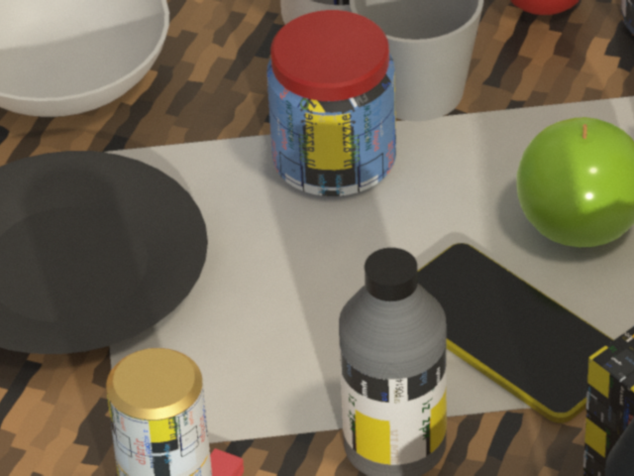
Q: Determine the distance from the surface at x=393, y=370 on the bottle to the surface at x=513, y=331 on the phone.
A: About 0.16 meters, straight-line.
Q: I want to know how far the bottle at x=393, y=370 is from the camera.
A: The bottle at x=393, y=370 sits about 1.57 meters away.
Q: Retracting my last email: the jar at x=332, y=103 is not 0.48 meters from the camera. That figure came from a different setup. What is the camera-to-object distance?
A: 1.76 meters, roughly.
